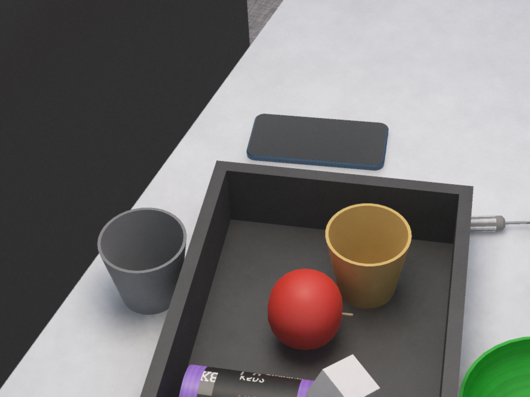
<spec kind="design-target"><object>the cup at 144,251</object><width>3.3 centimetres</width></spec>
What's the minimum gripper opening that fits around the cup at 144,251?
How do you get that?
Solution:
Distance from the camera ≈ 101.0 cm
Opposite edges: (97, 244), (180, 271)
Size in the image = √((180 - 97)² + (271 - 244)²) = 87 px
Focal length ≈ 1060 px
Actual size = distance from the camera · size in the image / focal length = 101.0 · 87 / 1060 = 8.3 cm
